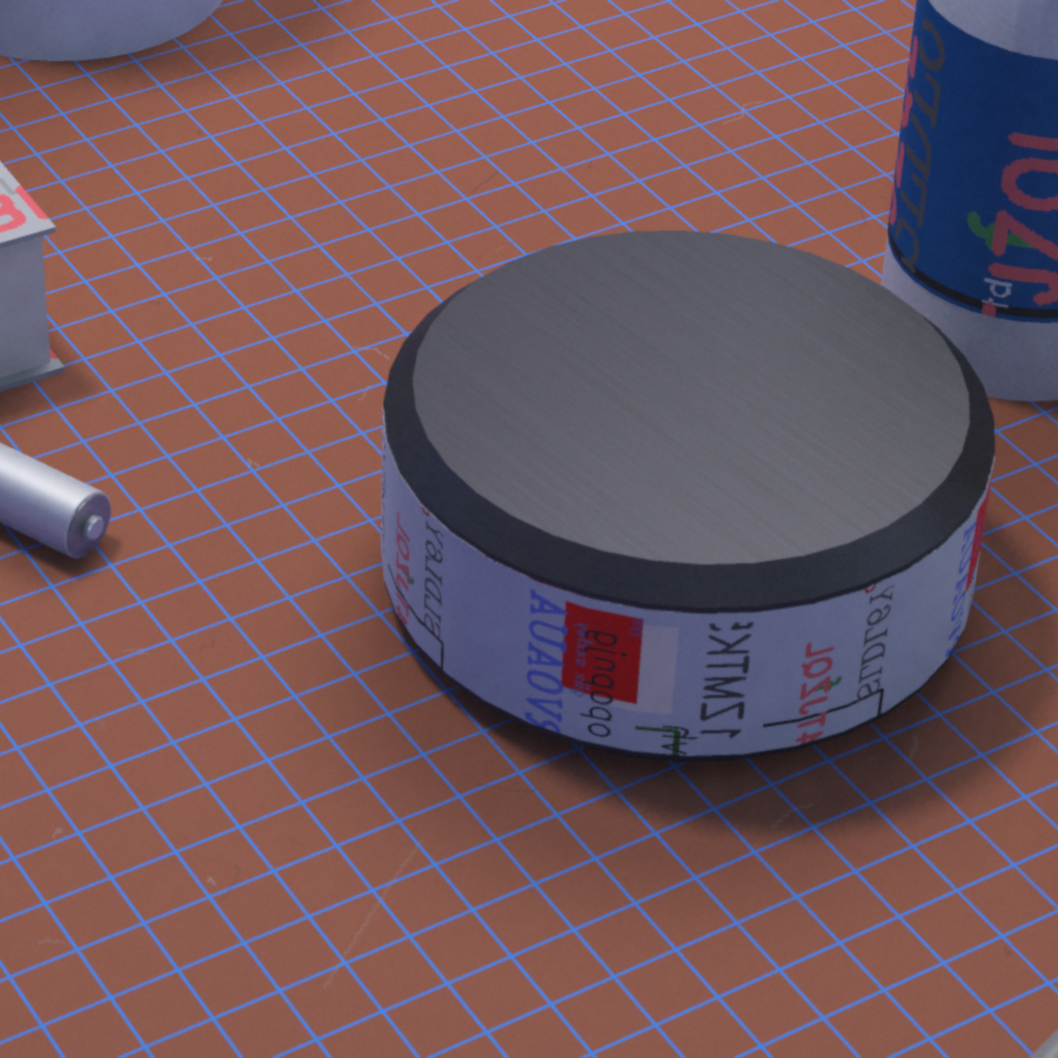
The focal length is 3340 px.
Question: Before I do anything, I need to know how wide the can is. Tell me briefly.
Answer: Somewhere near 3.2 in.

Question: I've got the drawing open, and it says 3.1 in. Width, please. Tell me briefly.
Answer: The answer is 3.1 in.

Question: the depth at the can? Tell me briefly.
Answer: 16.7 in from the camera.

